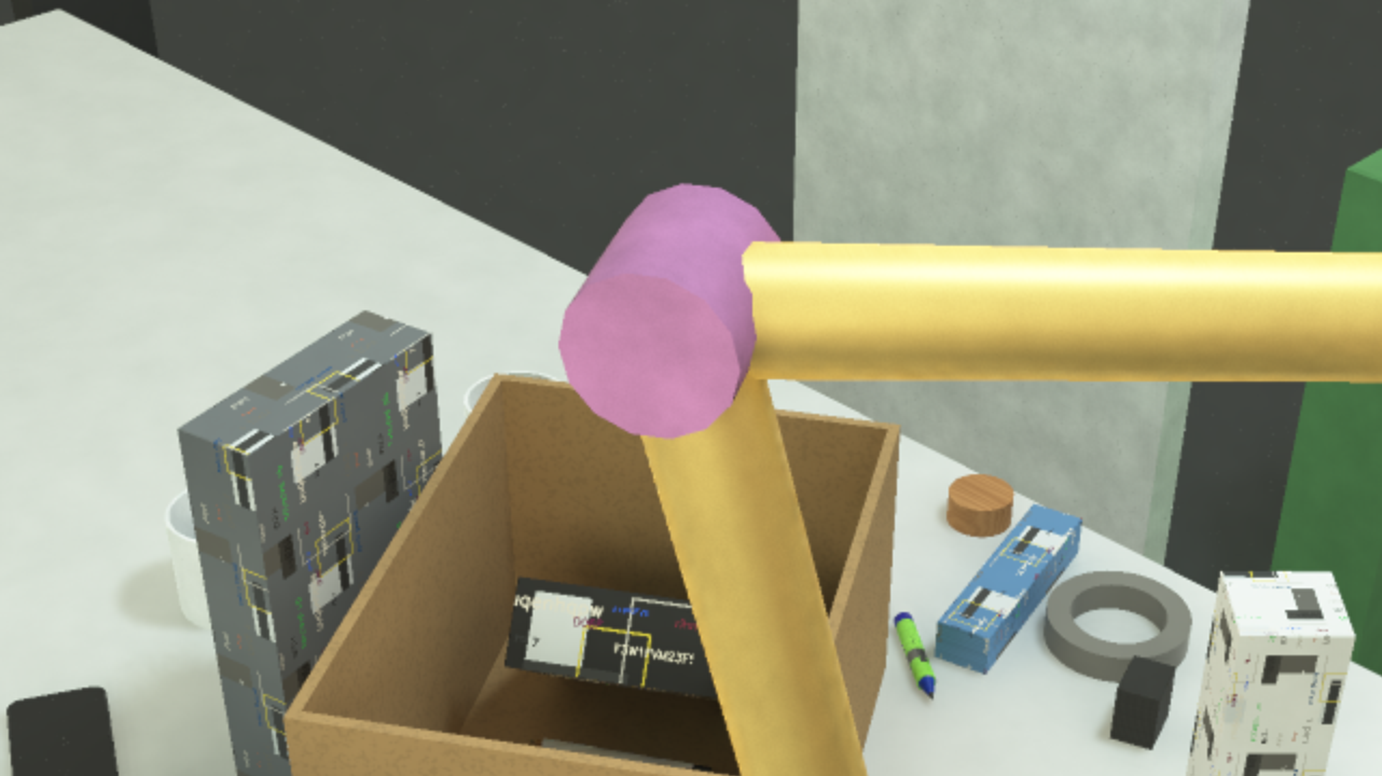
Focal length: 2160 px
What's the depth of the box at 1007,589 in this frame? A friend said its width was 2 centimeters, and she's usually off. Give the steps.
True size: about 5.3 cm
Edges: (981, 568), (1034, 608)
Size in pixels = sqrt((1034 - 981)^2 + (608 - 568)^2) = 66 px
Distance = focal length * true size / size in pixels = 2160 * 5.3 / 66 = 173.5 cm
